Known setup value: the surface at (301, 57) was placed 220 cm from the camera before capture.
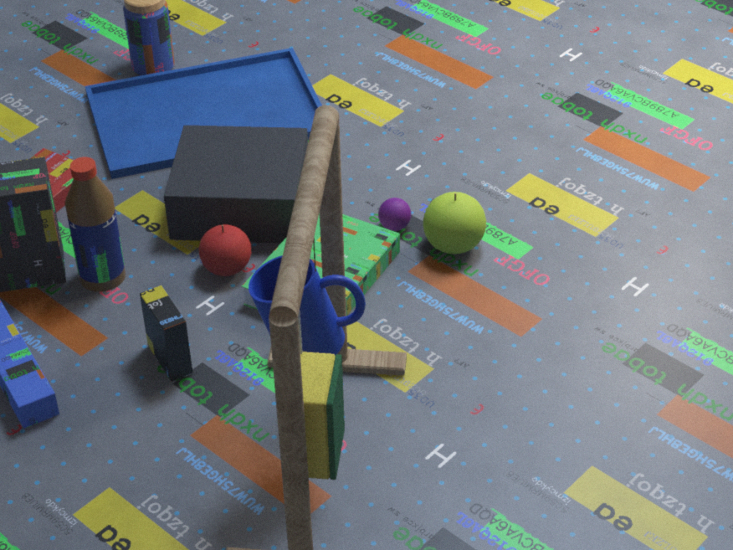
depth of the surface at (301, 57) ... 220 cm
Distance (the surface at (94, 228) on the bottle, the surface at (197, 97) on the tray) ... 43 cm
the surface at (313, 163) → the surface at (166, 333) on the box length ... 34 cm
